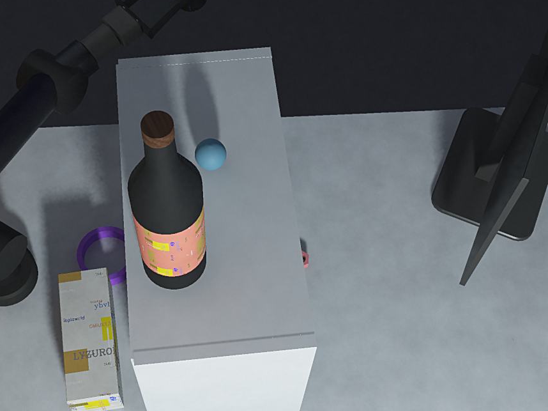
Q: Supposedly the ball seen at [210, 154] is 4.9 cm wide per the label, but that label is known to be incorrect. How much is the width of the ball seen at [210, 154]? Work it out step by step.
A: Distance from the camera ≈ 109.6 cm
Edges: (195, 154), (225, 154)
Size in the image = 225 - 195 = 30 px
Focal length ≈ 890 px
Real size = distance from the camera * size in the image / focal length = 109.6 * 30 / 890 = 3.7 cm
